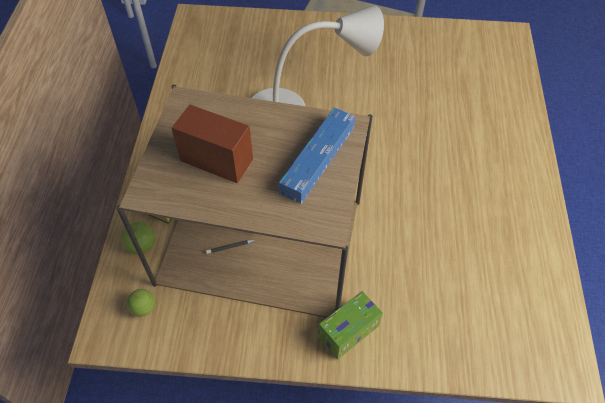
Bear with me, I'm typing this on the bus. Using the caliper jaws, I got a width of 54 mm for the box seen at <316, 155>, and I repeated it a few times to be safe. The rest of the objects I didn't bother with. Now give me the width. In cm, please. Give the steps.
True size = 5.4 cm (your figure)
There's nothing to calculate: the width is 5.4 cm.
